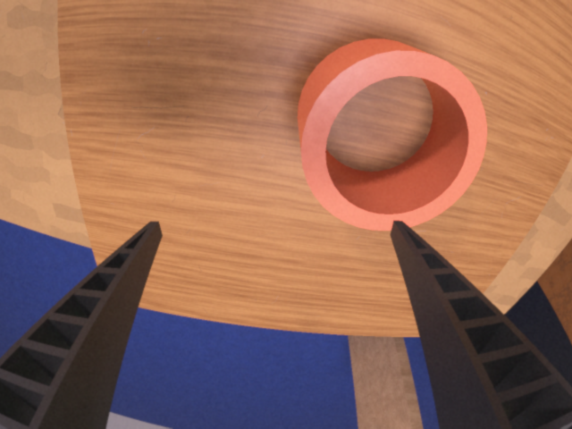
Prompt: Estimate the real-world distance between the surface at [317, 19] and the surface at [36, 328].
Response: approx. 18.5 centimetres

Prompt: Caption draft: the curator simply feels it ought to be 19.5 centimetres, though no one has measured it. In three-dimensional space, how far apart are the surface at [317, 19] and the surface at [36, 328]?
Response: approx. 18.5 centimetres

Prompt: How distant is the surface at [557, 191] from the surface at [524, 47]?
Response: approx. 14.5 centimetres

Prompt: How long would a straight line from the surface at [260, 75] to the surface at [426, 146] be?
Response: approx. 11.3 centimetres

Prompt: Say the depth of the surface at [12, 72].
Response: approx. 15.4 centimetres

